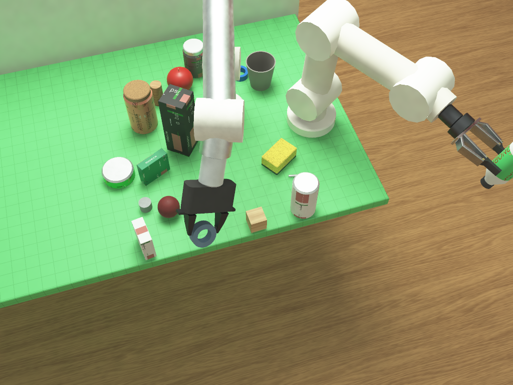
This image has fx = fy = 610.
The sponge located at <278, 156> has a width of 0.06 m.
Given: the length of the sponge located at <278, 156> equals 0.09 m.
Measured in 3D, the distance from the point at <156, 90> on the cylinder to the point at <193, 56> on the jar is 0.15 m.
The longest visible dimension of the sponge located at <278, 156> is 0.09 m.
